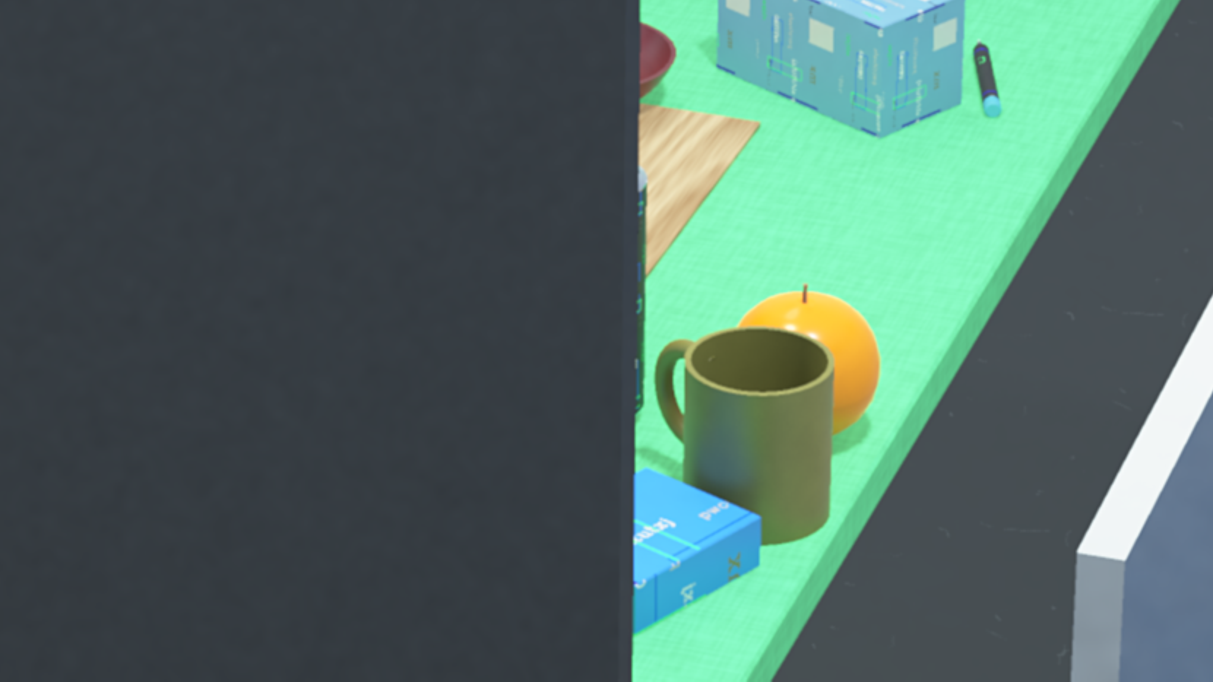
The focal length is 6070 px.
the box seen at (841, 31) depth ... 334 cm
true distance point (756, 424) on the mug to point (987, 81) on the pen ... 54 cm
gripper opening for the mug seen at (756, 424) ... 8 cm
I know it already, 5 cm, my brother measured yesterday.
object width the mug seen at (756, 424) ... 5 cm
